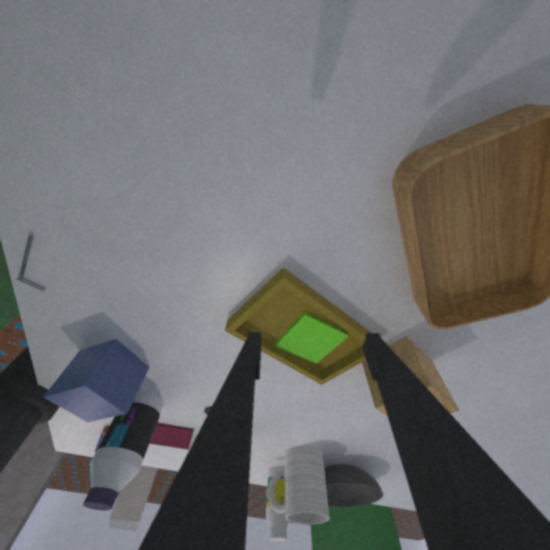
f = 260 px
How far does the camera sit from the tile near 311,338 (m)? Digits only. 0.272
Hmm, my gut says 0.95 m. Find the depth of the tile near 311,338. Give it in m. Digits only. 0.272
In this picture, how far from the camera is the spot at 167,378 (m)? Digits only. 0.336
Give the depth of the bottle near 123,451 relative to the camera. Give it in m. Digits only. 0.299
